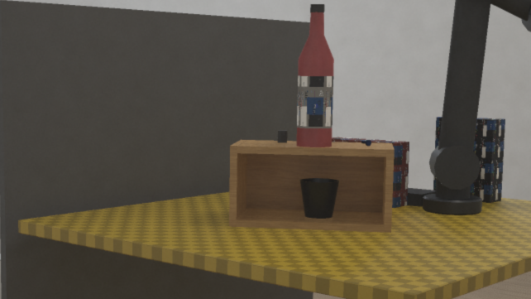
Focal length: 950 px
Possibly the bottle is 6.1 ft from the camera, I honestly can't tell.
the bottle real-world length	1 ft
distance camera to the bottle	6.6 ft
